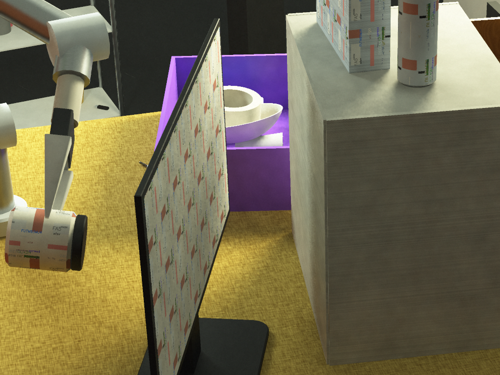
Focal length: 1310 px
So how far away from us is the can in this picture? Maybe 1.72 m.
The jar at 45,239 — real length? 0.11 m.
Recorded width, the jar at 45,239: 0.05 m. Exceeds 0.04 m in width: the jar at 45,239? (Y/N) Y
